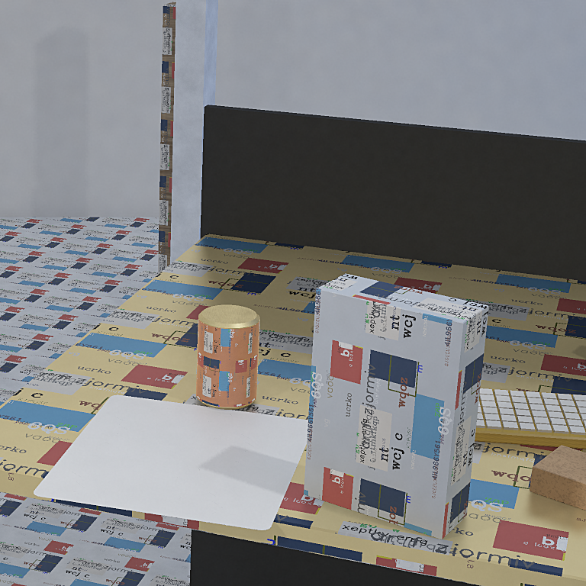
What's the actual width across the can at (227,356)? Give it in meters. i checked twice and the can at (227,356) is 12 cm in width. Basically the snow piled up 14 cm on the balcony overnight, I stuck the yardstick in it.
0.12
